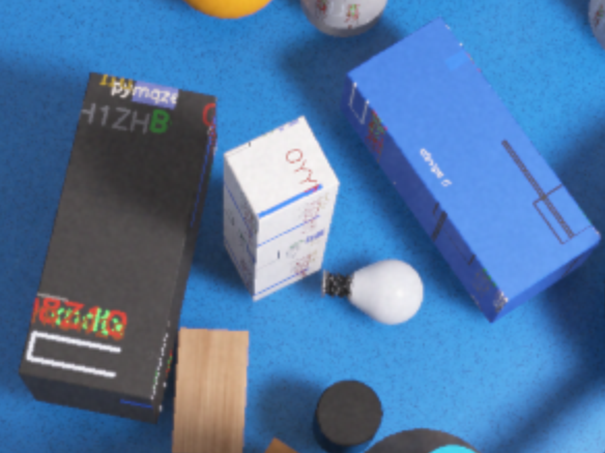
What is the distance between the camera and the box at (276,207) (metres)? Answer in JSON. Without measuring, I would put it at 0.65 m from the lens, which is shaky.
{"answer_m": 0.866}

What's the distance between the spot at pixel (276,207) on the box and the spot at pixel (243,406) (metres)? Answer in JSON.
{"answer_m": 0.172}

